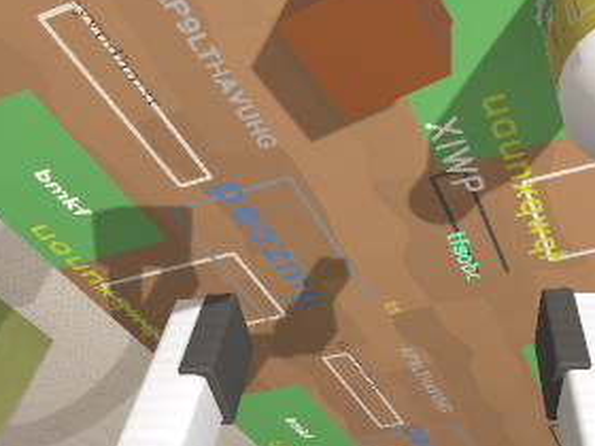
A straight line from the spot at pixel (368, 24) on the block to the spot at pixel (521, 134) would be 10 cm long.
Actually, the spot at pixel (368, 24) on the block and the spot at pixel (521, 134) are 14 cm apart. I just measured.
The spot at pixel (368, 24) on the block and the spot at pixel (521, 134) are 14 cm apart.
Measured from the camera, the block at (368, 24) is 25 cm away.
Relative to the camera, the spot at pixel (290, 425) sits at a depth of 64 cm.
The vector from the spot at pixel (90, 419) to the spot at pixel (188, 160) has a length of 277 cm.
